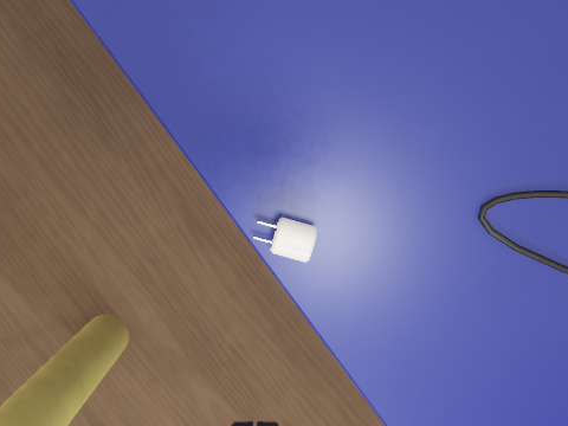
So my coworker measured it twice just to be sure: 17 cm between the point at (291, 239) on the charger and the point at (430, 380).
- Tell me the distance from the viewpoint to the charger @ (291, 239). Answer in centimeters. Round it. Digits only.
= 42
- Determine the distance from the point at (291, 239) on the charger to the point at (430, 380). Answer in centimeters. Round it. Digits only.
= 17
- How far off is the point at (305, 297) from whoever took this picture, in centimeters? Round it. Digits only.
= 45
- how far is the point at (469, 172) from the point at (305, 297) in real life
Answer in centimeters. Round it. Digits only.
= 16
